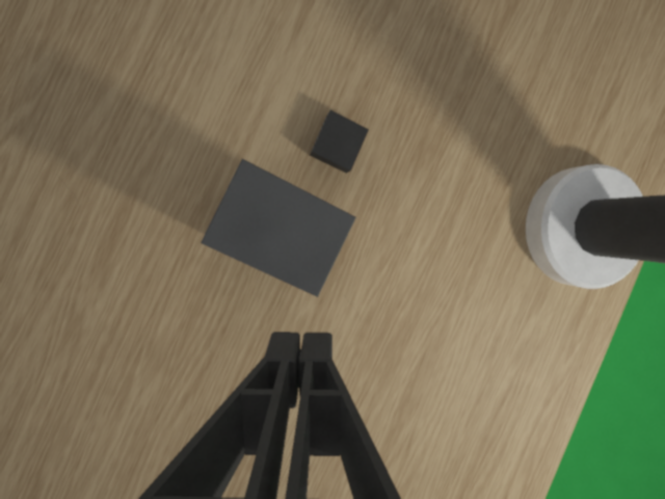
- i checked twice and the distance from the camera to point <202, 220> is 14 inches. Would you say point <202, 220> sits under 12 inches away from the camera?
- No
